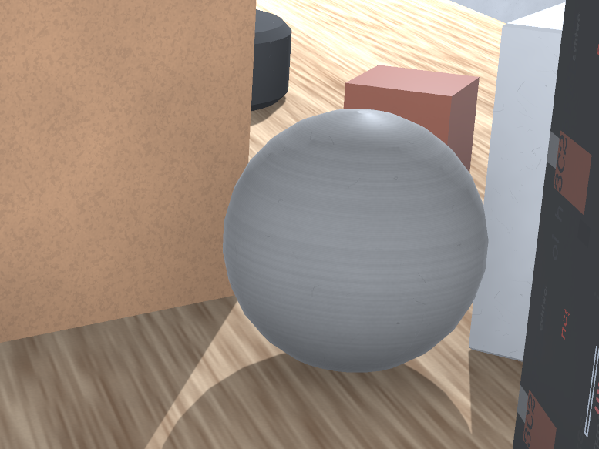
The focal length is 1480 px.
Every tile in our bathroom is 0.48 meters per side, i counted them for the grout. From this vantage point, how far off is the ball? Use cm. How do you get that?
True size ≈ 6.4 cm
Edge pixels: (232, 290), (477, 190)
Size in the image = √((477 − 232)² + (290 − 190)²) = 265 px
Distance from the camera = focal length × true size / size in the image = 1480 × 6.4 / 265 = 35.7 cm
